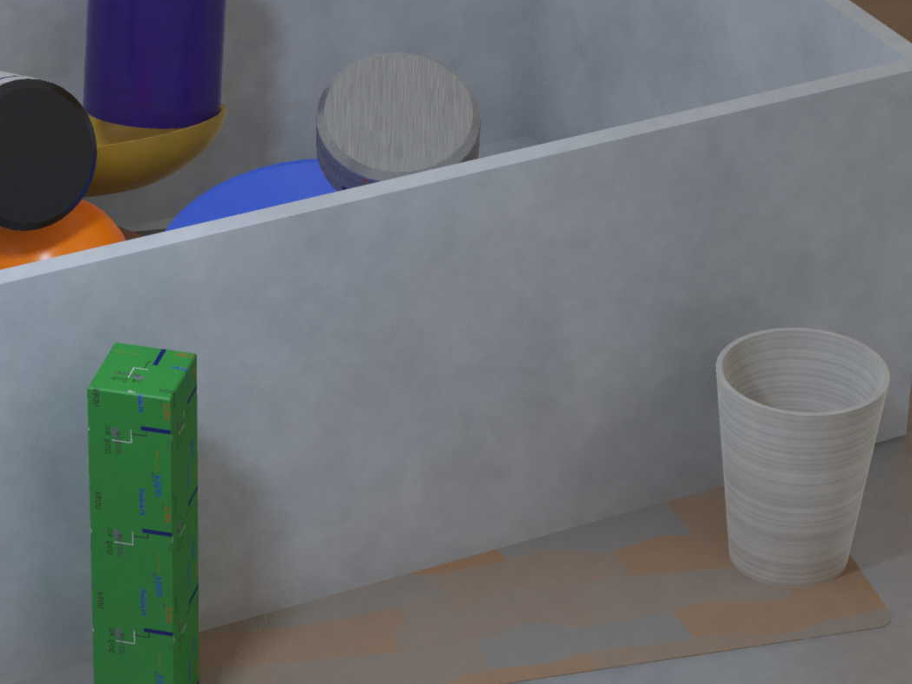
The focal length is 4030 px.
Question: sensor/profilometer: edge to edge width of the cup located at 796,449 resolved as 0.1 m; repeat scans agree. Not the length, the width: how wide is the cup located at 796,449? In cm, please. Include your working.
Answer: True span = 10.0 cm (as stated)
So the width is 10.0 cm.
